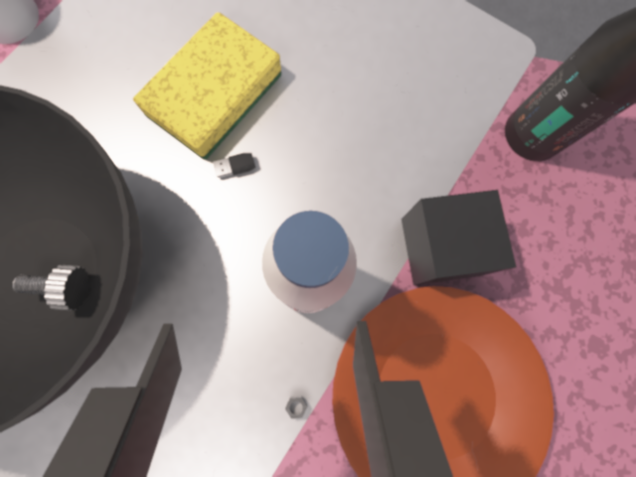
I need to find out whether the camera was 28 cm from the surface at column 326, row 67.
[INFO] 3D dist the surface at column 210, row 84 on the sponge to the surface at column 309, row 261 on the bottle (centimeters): 19
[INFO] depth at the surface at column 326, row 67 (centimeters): 31
